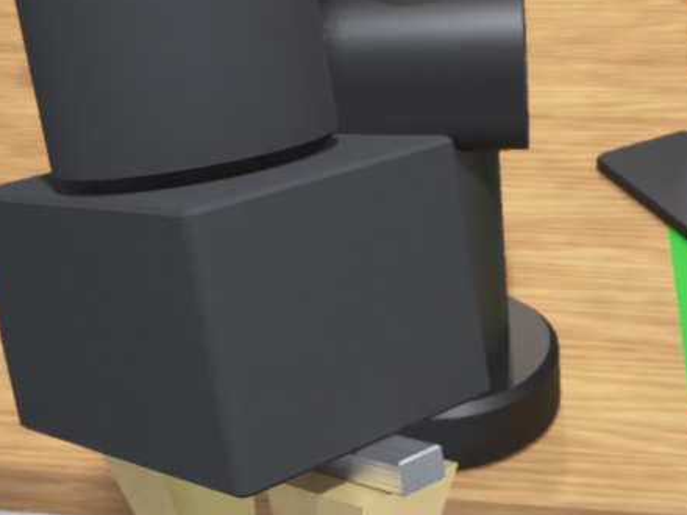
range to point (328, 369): 242 mm
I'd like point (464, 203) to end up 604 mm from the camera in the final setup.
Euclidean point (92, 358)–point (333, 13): 338 mm
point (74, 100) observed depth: 248 mm
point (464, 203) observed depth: 613 mm
